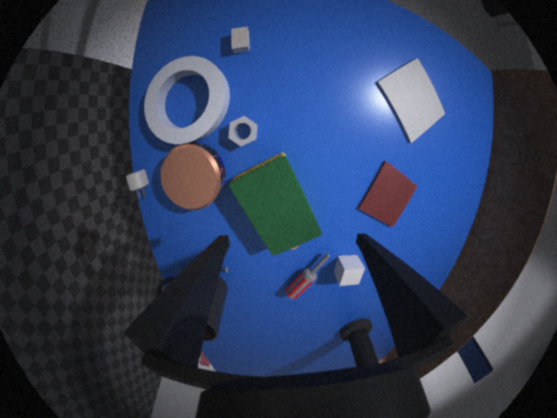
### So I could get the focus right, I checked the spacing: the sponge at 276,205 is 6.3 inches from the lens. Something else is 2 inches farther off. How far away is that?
8.3 inches

